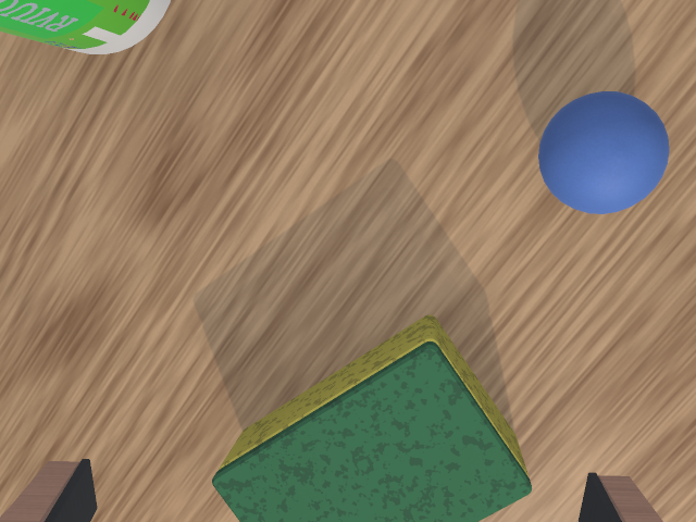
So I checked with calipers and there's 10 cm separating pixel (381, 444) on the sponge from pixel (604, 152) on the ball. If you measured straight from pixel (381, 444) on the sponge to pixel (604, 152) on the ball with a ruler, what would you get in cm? 10 cm
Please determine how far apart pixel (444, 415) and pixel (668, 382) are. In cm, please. About 8 cm
